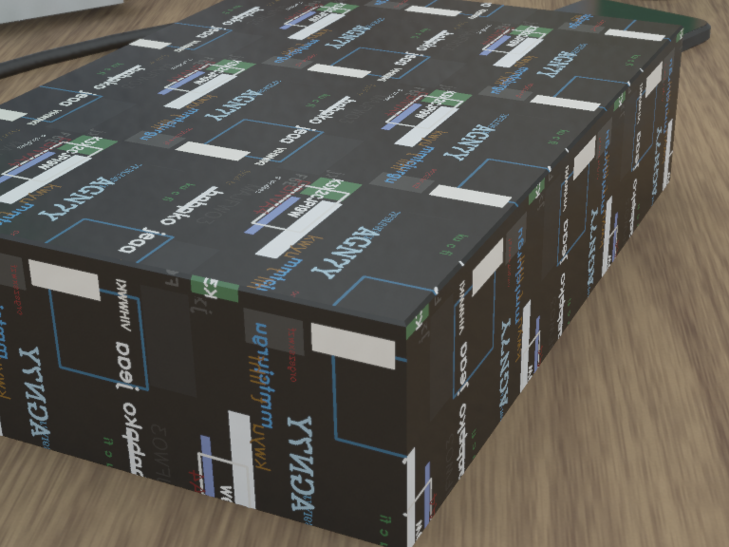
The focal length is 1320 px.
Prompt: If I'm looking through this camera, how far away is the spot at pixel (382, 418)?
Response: About 274 millimetres

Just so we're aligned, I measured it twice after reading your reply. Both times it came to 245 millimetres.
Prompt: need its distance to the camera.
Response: 245 millimetres

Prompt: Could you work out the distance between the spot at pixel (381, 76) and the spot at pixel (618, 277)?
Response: About 85 millimetres

